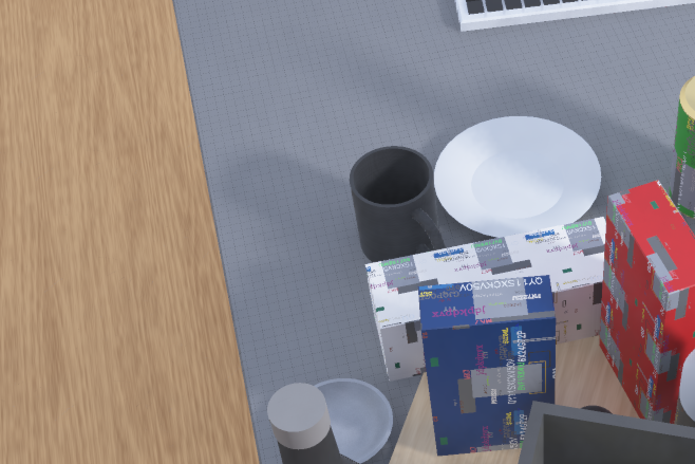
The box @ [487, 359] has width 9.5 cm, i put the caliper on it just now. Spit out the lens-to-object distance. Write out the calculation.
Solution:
Actual size: about 9.5 cm, as given
Endpoints: (426, 371), (555, 359)
Apparent size = sqrt((555 - 426)^2 + (371 - 359)^2) = 130 px
Focal length: about 1290 px
Distance = focal length * actual size / apparent size = 1290 * 9.5 / 130 = 94.3 cm
